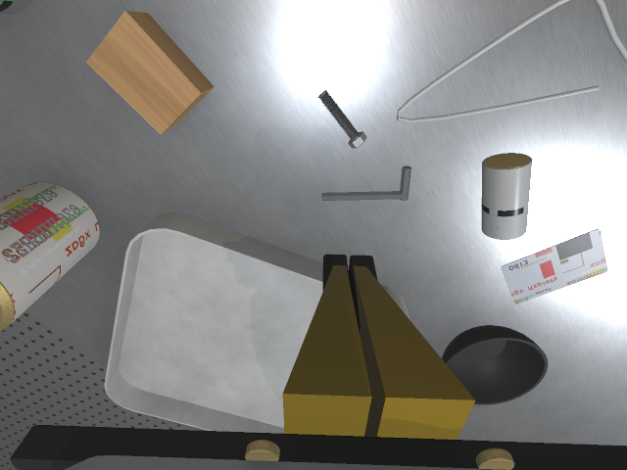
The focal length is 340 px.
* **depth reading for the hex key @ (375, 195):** 0.287 meters
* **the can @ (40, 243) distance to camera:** 0.251 meters
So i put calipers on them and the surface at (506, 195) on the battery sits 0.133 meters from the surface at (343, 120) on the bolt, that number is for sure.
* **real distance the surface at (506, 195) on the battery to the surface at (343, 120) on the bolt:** 0.133 meters
